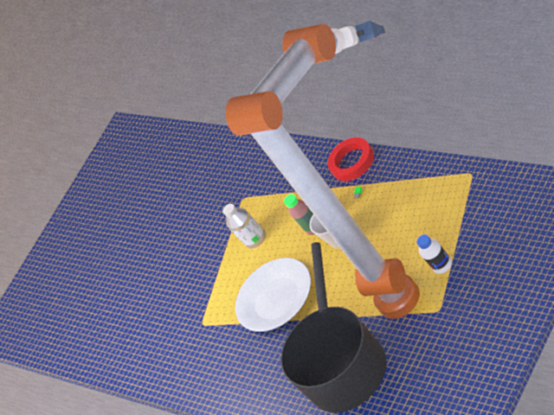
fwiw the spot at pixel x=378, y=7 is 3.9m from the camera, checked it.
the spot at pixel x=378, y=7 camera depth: 3.9m
